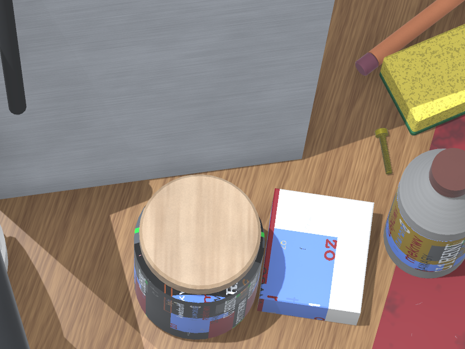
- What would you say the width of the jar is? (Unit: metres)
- The physical width of the jar comes out to 0.09 m.
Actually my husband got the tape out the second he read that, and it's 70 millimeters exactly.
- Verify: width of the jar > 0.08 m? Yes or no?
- No.
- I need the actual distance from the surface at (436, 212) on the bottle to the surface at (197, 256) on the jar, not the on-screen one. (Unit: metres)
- As the crow flies, the surface at (436, 212) on the bottle to the surface at (197, 256) on the jar is 0.13 m.
